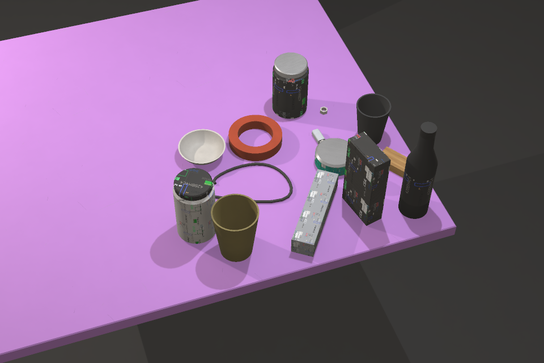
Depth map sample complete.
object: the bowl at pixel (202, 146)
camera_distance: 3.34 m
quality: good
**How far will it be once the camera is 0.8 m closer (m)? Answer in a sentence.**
Going by the figure you gave, it's 2.54 m.

